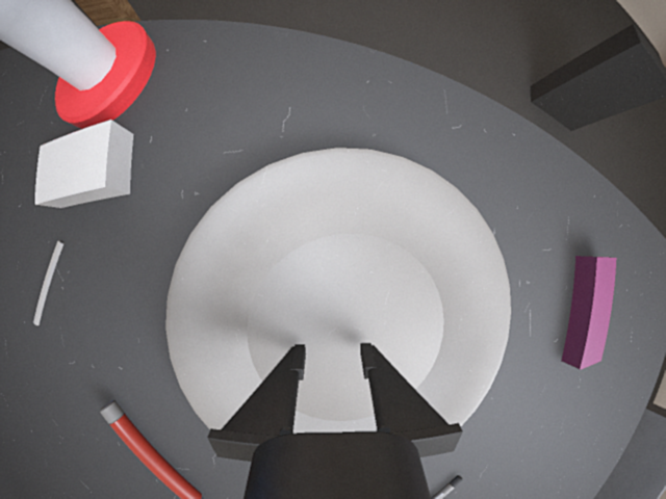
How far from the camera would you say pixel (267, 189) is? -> 14.7 cm
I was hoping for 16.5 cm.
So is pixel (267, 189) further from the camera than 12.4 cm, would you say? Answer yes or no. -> Yes
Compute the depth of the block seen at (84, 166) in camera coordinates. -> 12 cm
